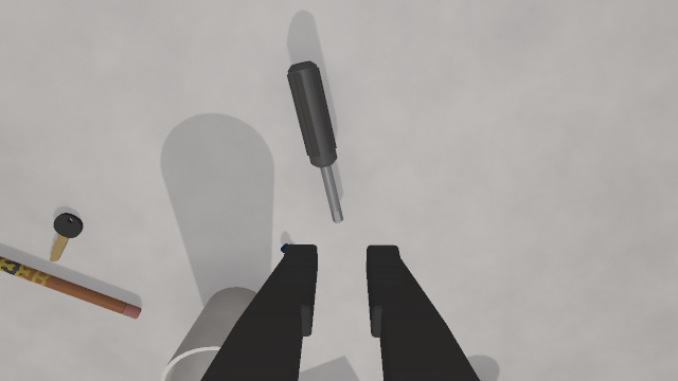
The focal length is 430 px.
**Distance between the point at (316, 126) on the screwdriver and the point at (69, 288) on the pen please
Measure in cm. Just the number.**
24.2

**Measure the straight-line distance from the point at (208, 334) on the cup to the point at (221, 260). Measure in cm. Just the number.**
7

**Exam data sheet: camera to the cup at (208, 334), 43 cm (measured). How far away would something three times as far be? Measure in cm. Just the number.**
129

